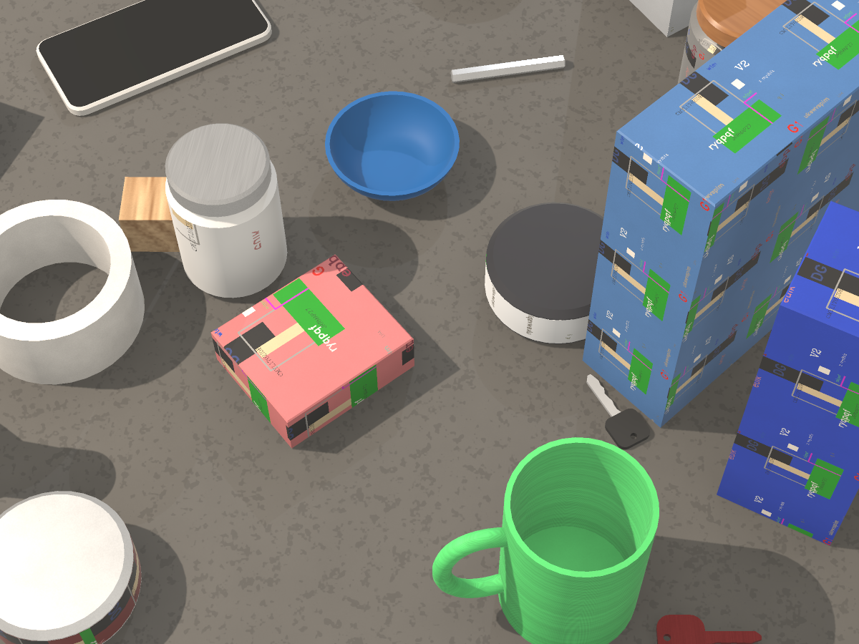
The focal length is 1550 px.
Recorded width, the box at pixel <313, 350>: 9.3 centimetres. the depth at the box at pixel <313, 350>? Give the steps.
Physical span ≈ 9.3 cm, as given
Endpoints: (246, 393), (380, 303)
Span in pixels = sqrt((380 - 246)^2 + (393 - 303)^2) = 161 px
Distance = focal length * physical span / span in pixels = 1550 * 9.3 / 161 = 89.5 cm
